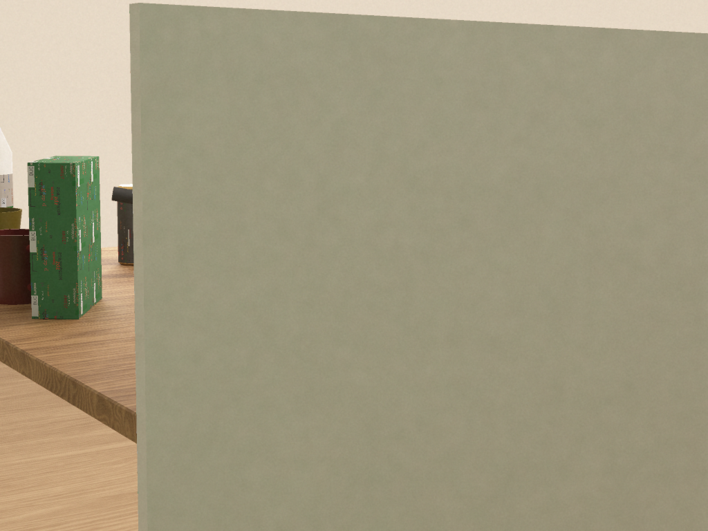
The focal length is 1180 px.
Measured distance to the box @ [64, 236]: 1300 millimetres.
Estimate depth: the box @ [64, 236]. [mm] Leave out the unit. 1300
